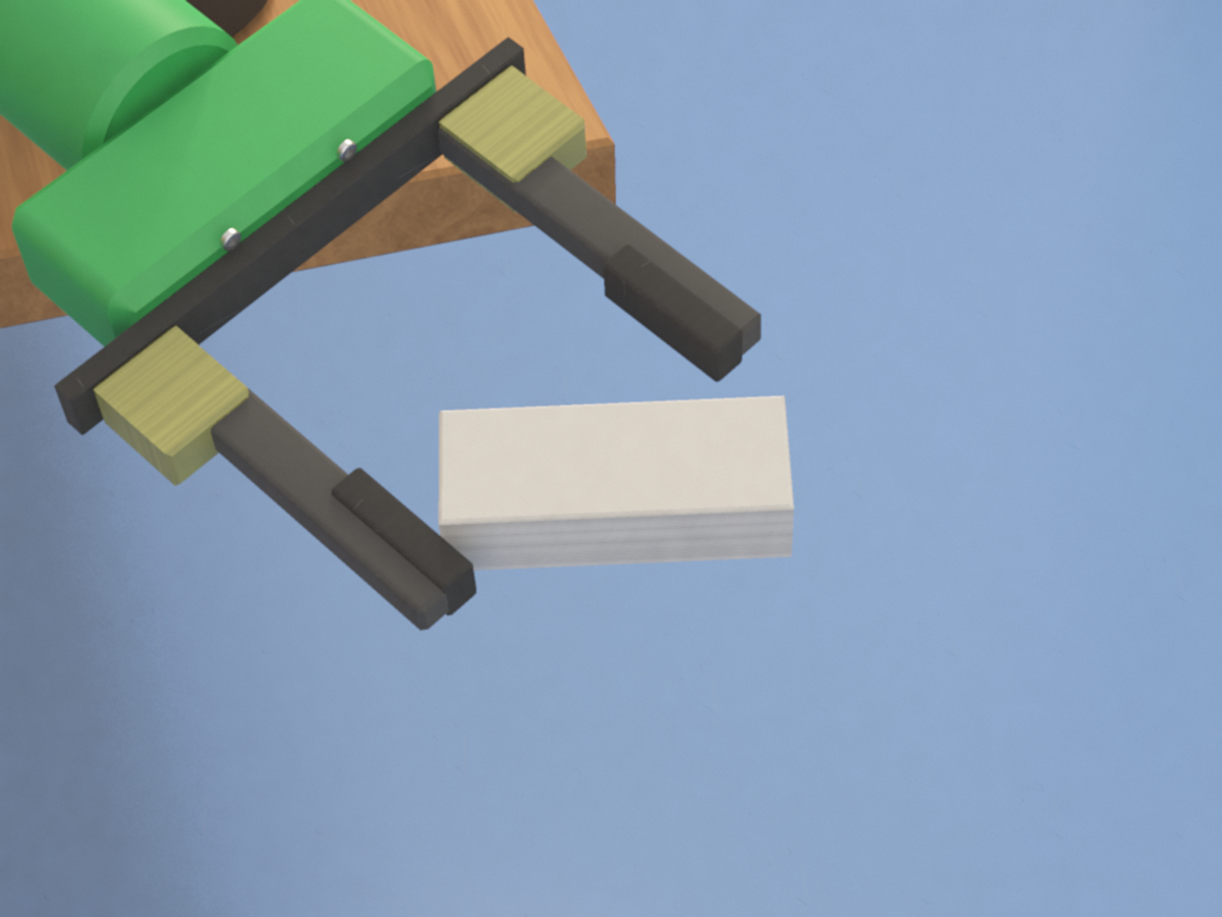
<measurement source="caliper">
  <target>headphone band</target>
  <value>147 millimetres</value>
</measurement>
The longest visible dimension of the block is 71 millimetres.
